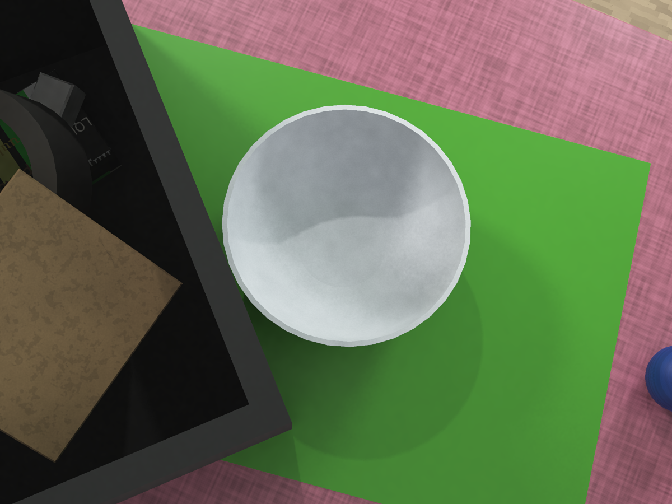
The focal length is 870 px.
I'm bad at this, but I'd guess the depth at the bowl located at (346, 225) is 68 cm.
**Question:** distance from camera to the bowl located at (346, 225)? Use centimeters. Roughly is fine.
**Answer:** About 57 cm from the camera.

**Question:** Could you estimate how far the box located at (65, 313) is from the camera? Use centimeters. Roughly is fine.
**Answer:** The depth is 39 cm.

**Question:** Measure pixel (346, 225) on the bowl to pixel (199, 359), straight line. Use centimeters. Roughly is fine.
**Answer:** Roughly 13 cm.

